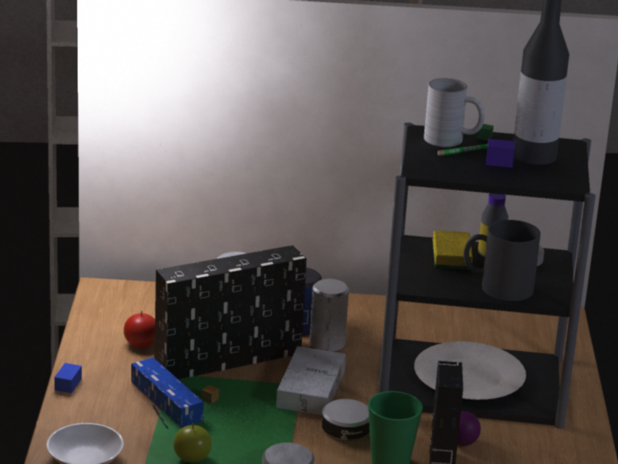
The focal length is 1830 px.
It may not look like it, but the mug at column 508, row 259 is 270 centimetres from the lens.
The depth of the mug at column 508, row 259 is 270 centimetres.
